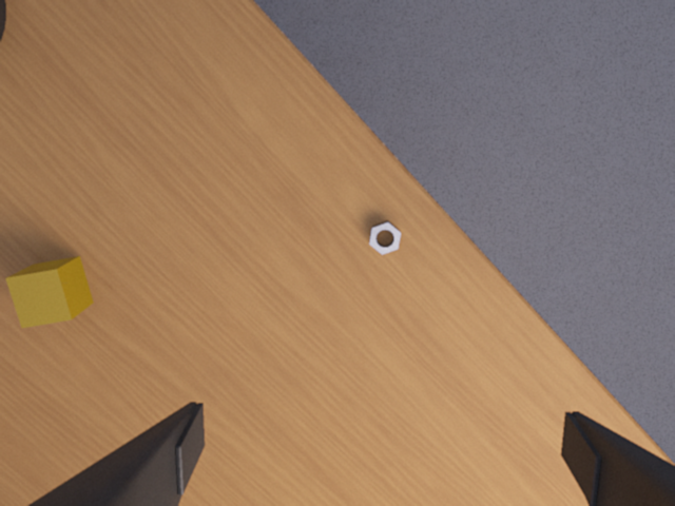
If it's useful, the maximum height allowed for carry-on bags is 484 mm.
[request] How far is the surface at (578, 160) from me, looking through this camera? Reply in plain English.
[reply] I'd say 1144 mm.
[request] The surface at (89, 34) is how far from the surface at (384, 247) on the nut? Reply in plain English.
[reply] roughly 236 mm
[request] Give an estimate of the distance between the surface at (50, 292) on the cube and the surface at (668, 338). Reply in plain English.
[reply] Around 1164 mm, point to point.
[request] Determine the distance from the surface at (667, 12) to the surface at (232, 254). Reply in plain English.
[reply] ~992 mm
